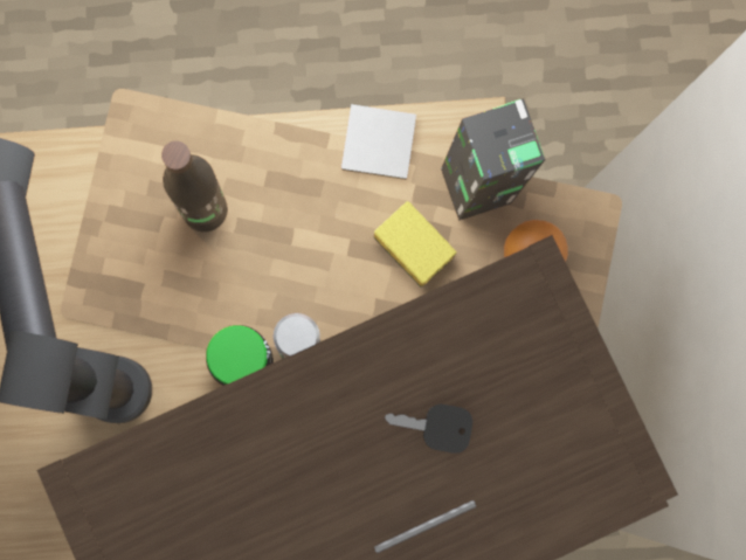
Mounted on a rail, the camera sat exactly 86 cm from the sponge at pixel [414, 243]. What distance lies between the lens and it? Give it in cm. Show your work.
Distance ≈ 86.0 cm (given)
Answer: 86.0 cm
